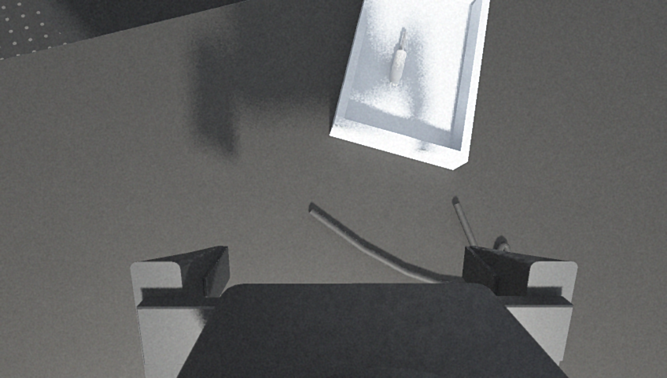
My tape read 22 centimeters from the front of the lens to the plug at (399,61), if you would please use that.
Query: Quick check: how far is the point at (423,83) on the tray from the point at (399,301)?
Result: approx. 17.9 centimeters
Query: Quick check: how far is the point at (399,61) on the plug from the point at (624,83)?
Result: approx. 17.6 centimeters
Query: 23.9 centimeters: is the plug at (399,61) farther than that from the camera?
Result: nope
